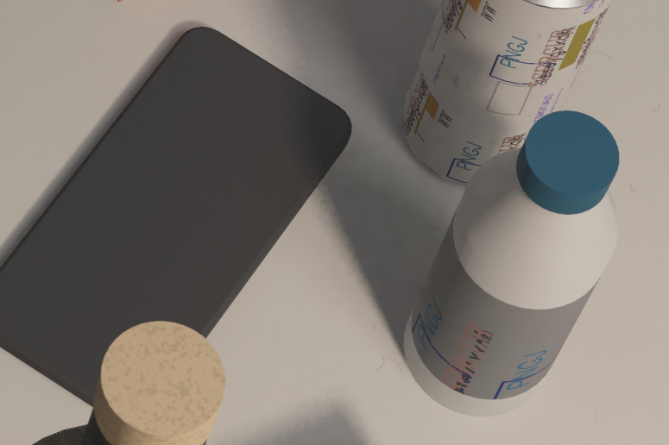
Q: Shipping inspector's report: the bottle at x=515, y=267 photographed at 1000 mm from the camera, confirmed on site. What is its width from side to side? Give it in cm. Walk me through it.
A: Depth ≈ 100.0 cm (given)
Opposite edges: (447, 229), (590, 294)
Size in the image = √((590 − 447)² + (294 − 229)²) = 157 px
Focal length ≈ 3180 px
Real size = depth × size in the image / focal length = 100.0 × 157 / 3180 = 4.9 cm
